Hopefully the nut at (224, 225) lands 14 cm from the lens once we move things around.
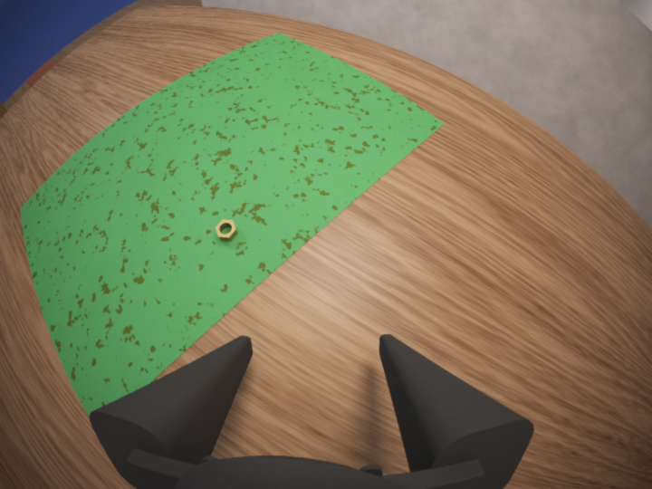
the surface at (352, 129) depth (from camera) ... 23.5 cm
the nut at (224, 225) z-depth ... 18.7 cm
